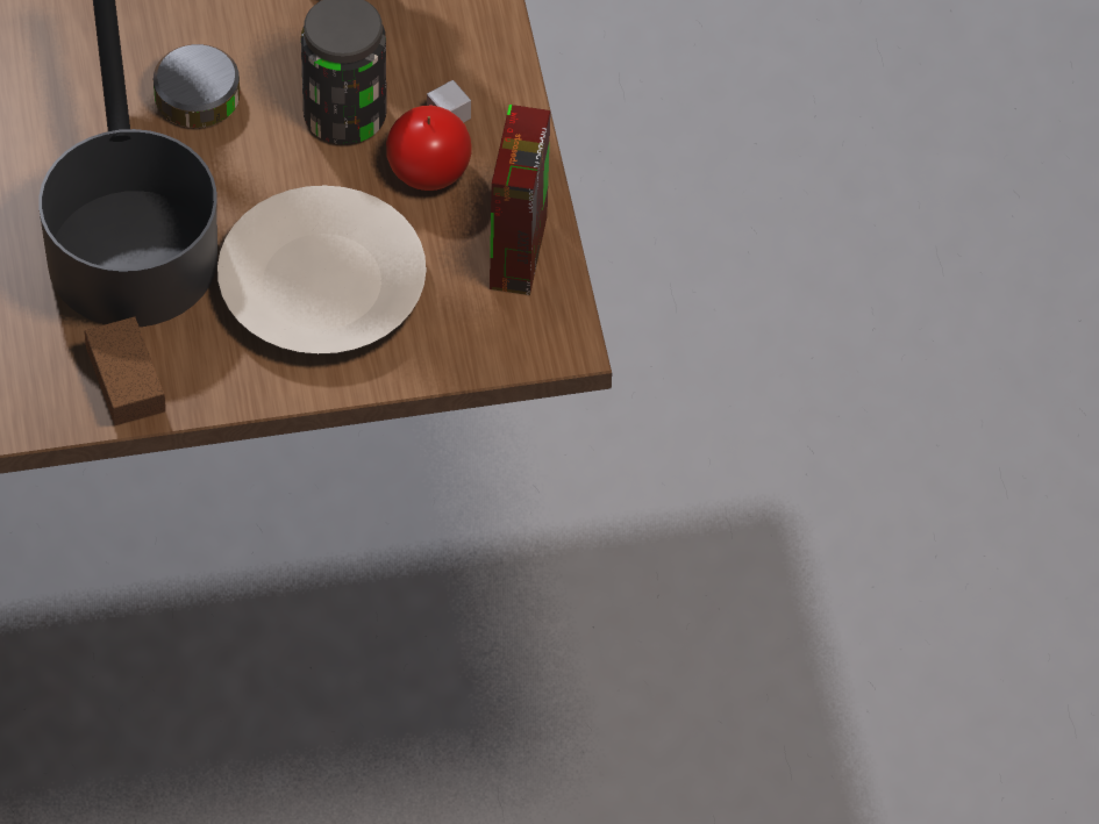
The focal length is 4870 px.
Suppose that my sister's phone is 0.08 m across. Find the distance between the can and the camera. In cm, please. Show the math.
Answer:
Actual size ≈ 8.4 cm
Opposite edges: (154, 86), (238, 86)
Apparent size = 238 - 154 = 84 px
Distance = focal length × actual size / apparent size = 4870 × 8.4 / 84 = 487.0 cm
